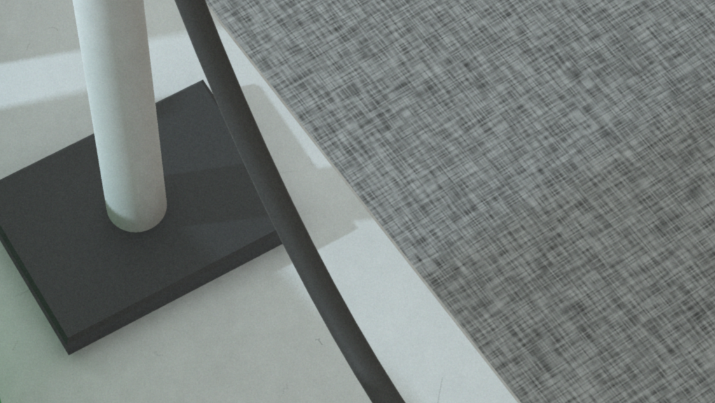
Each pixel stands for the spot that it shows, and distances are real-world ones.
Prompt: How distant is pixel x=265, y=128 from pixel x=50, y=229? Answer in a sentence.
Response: The segment joining pixel x=50, y=229 and pixel x=265, y=128 has a length of 12 cm.

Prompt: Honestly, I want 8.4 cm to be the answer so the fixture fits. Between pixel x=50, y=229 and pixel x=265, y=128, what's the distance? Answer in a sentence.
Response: The segment joining pixel x=50, y=229 and pixel x=265, y=128 has a length of 12 cm.

